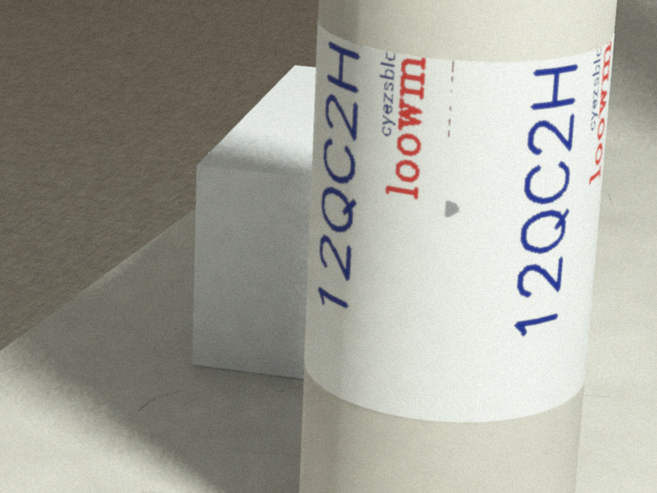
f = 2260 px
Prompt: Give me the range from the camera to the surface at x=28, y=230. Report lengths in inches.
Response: 103 inches

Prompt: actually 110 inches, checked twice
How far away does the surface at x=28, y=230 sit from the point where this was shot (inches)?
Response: 110 inches

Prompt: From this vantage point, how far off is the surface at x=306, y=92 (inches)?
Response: 26.3 inches

